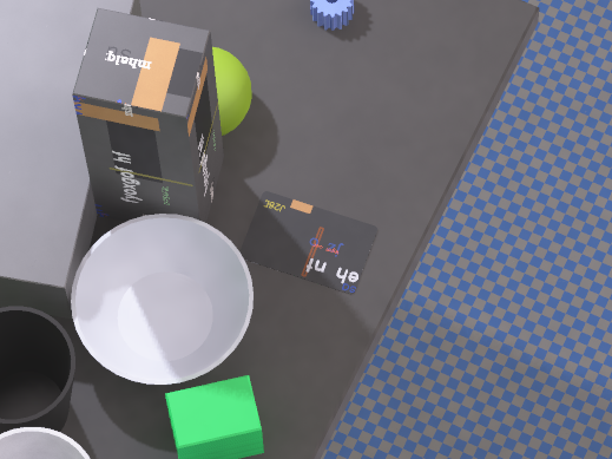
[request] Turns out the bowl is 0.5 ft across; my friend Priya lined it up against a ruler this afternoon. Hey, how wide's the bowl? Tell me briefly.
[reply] 0.5 ft
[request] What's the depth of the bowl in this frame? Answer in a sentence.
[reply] The depth is 8.8 ft.
